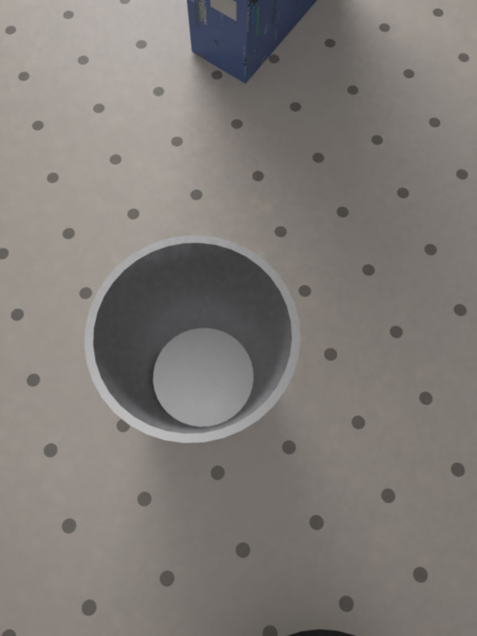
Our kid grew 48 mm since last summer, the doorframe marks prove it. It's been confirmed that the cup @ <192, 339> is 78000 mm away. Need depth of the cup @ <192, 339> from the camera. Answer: It looks closer to 277 mm, so I'd double-check that 78000 mm.
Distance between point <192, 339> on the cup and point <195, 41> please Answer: Approx. 169 mm
